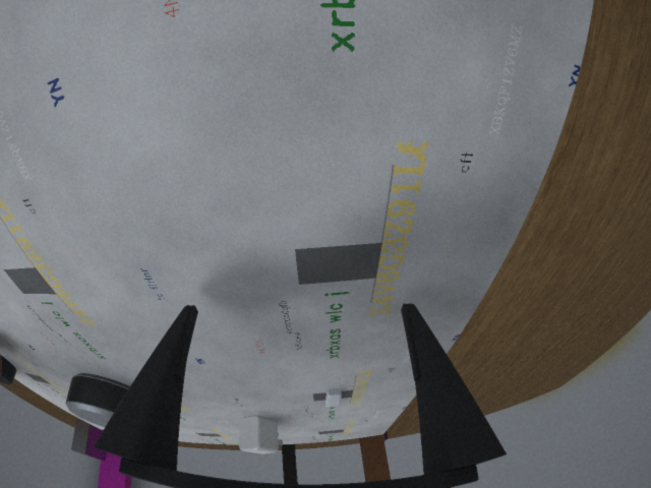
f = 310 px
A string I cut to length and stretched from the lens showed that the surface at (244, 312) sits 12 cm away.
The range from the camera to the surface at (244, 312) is 12 cm.
